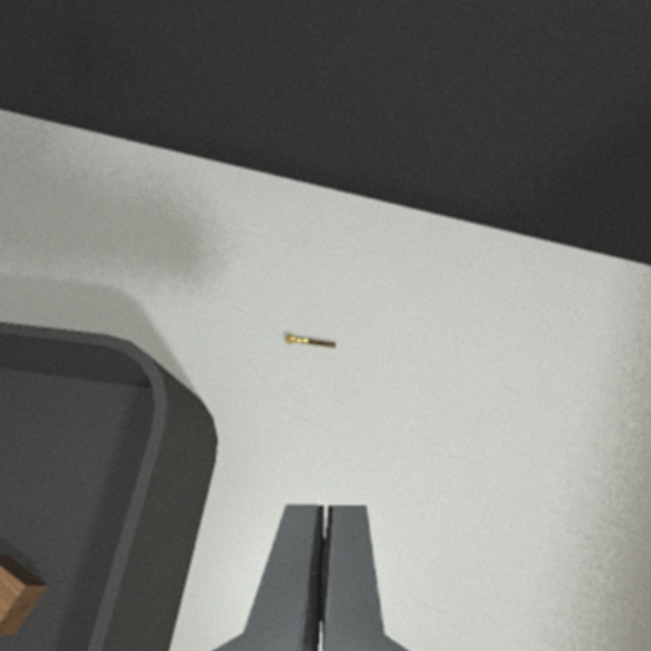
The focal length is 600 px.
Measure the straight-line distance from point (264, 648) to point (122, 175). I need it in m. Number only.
0.45

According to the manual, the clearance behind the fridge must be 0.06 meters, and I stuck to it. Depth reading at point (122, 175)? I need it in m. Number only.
0.48

